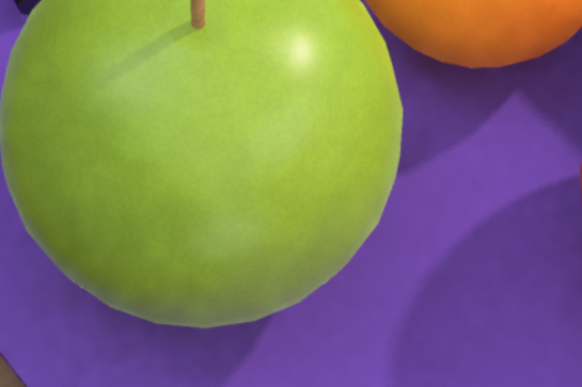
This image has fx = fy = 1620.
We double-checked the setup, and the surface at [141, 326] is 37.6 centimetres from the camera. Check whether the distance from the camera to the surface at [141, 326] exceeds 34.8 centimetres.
yes
